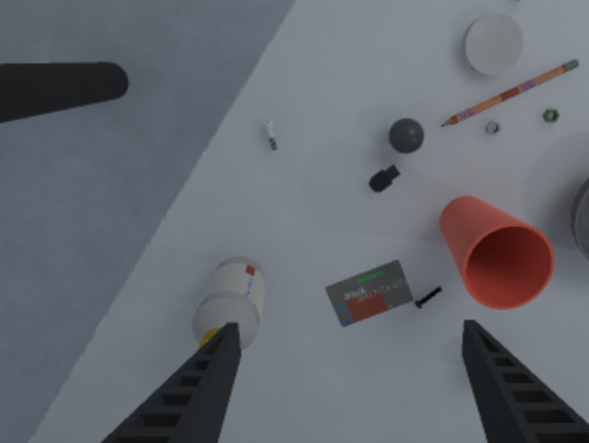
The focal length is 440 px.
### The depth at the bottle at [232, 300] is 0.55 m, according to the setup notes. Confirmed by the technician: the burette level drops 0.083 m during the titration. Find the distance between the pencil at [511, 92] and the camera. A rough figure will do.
0.55 m from the camera.

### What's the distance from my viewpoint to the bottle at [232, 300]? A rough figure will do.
No need to estimate: it's 0.55 m.

